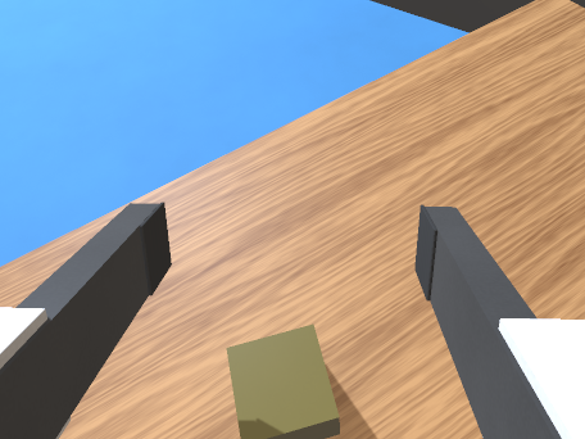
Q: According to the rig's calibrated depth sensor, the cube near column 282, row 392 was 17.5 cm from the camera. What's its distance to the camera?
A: 17.5 cm
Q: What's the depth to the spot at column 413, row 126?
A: 29 cm
